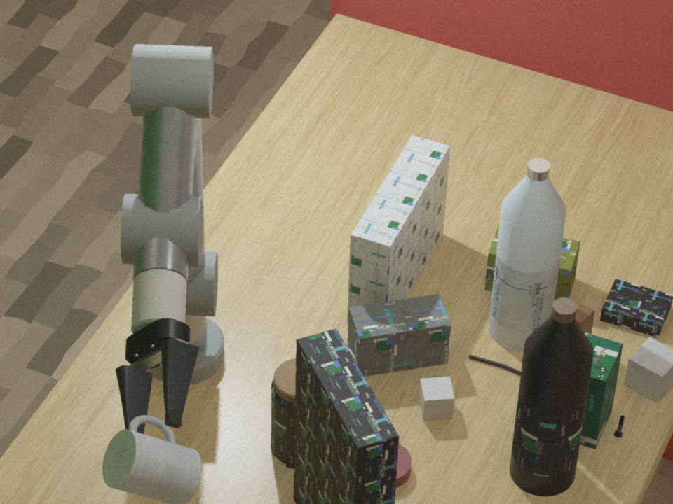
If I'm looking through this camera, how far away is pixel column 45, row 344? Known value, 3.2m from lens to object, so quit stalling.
3.2m
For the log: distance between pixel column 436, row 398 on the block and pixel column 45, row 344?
1.1m
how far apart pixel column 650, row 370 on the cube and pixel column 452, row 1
0.6m
